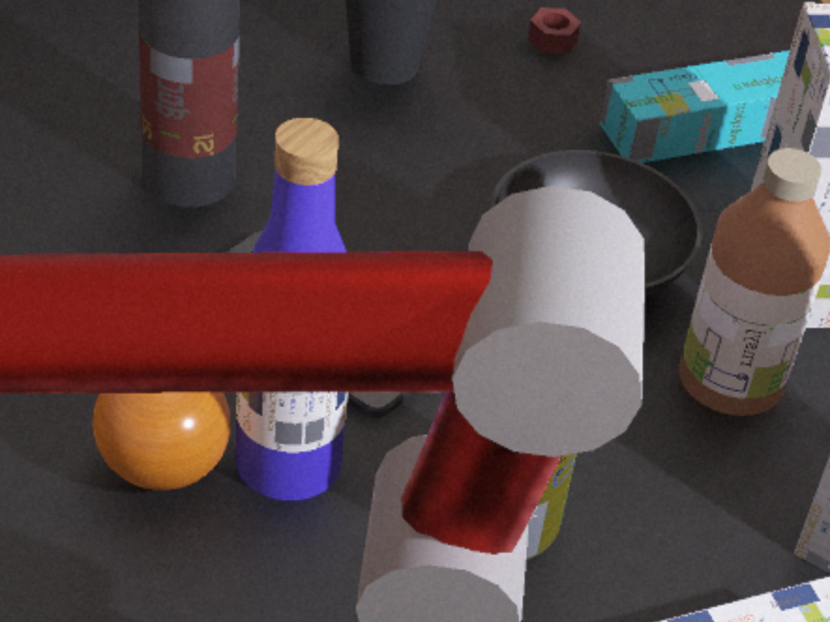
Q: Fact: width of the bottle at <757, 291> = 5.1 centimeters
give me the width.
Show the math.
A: Real size = 5.1 cm, as given
There's nothing to calculate: the width is 5.1 cm.
